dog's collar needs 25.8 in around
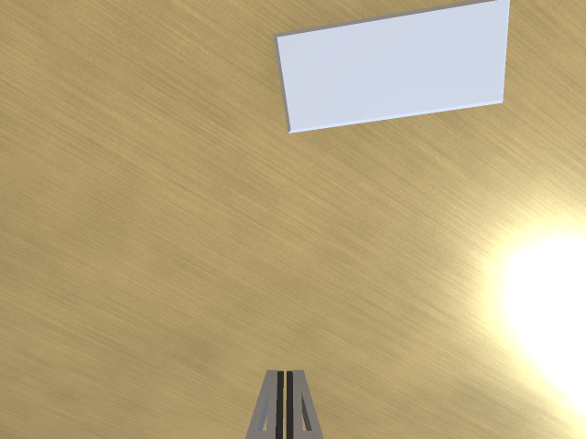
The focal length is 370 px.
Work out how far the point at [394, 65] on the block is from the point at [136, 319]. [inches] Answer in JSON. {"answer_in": 5.3}
